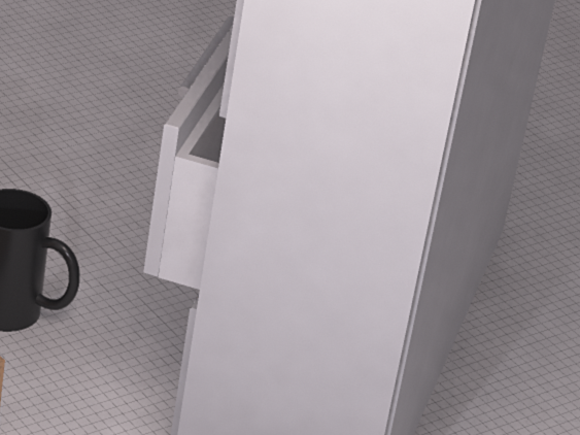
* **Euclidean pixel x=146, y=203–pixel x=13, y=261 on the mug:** 0.9 feet
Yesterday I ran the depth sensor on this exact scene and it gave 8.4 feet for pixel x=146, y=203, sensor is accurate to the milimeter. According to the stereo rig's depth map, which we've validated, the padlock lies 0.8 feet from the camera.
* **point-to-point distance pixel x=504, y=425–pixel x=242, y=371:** 1 foot
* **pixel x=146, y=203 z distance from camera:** 8.4 feet
